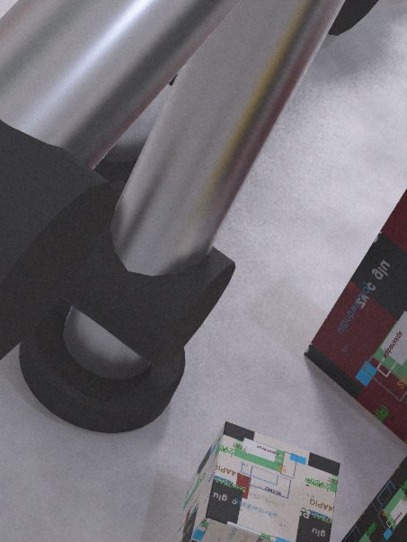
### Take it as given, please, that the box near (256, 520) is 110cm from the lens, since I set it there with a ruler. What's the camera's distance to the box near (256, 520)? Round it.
110cm

